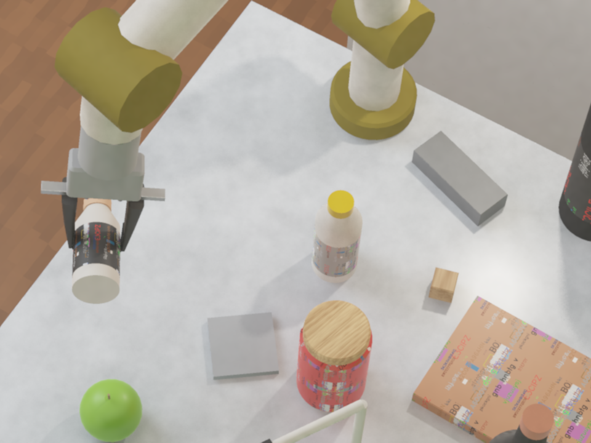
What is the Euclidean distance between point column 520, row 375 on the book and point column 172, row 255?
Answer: 1.4 ft
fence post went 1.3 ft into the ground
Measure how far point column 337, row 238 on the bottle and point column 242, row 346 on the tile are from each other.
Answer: 0.5 ft
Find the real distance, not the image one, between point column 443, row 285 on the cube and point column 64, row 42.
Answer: 2 ft
